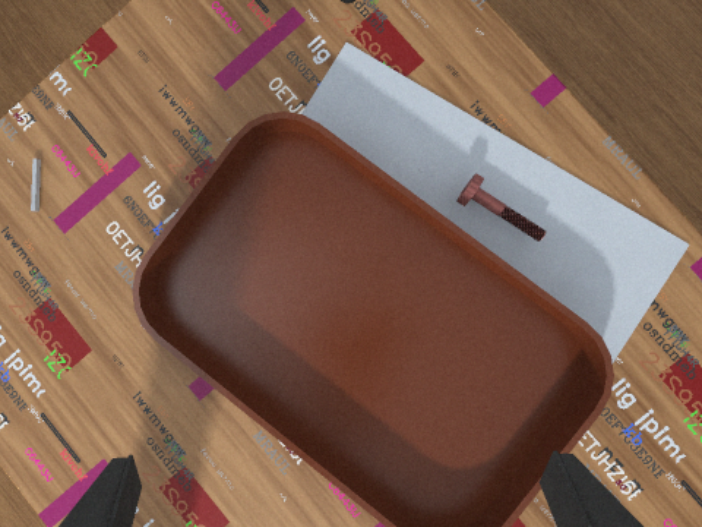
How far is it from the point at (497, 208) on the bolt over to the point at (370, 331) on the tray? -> about 12.7 centimetres
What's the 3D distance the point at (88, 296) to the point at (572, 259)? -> about 36.9 centimetres
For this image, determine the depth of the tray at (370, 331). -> about 40.1 centimetres
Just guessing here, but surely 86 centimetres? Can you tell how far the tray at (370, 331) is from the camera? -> about 40.1 centimetres
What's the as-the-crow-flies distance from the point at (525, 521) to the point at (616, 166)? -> about 26.8 centimetres
